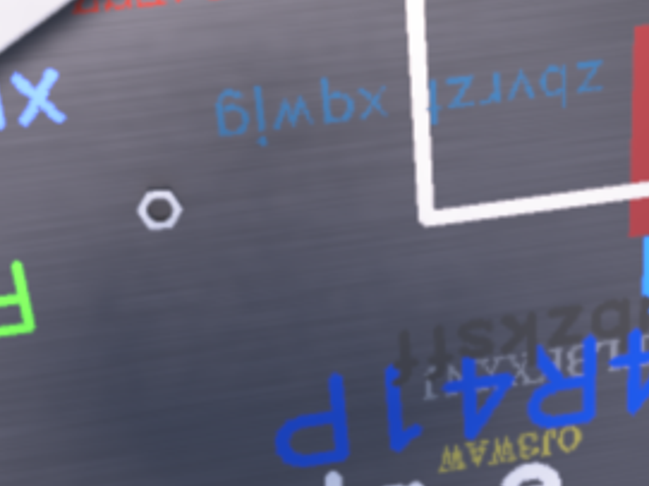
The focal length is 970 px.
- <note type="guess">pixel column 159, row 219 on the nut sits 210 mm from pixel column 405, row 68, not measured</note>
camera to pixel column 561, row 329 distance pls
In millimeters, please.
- Somewhere near 279 mm.
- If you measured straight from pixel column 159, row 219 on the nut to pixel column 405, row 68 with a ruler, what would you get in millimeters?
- approx 74 mm
